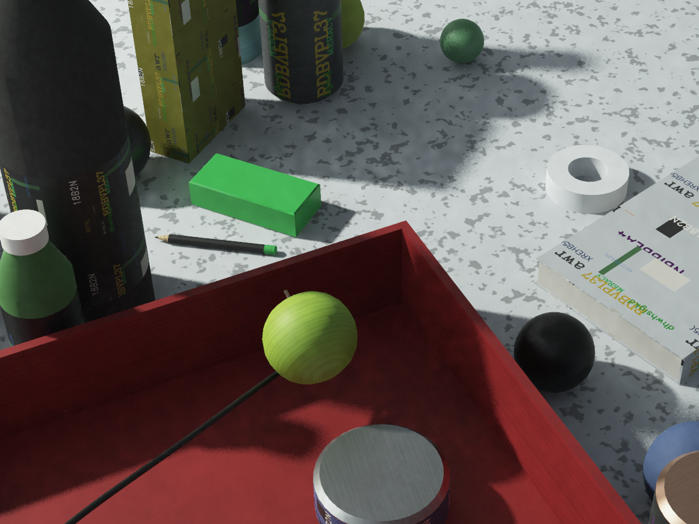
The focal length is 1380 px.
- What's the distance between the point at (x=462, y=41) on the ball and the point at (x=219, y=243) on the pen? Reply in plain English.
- The point at (x=462, y=41) on the ball and the point at (x=219, y=243) on the pen are 31.5 cm apart.
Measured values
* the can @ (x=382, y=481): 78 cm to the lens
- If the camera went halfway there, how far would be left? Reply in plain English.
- That would be 39 cm.
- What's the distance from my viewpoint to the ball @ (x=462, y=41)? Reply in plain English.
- The range from the camera to the ball @ (x=462, y=41) is 112.8 cm.
